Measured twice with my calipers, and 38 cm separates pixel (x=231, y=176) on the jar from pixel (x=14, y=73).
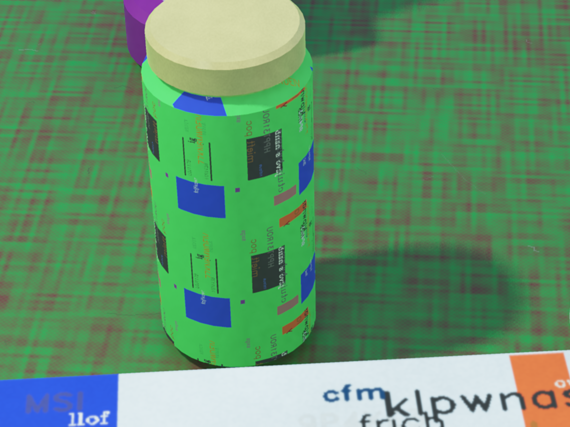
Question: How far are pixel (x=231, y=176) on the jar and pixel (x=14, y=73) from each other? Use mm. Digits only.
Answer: 380

